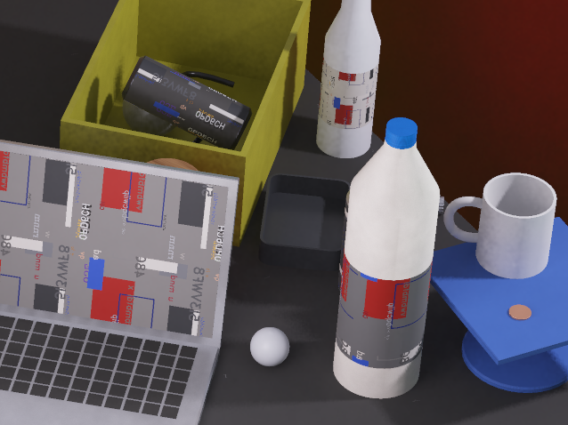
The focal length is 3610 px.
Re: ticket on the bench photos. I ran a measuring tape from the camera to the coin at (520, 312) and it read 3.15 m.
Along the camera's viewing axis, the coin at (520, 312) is 3.15 m out.
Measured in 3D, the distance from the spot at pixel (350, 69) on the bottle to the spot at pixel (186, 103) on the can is 0.16 m.
